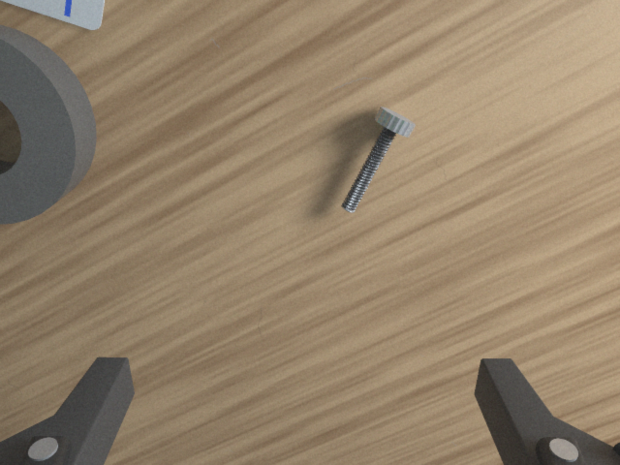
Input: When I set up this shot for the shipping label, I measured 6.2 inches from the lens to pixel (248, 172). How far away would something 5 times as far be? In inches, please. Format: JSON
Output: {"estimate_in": 31}
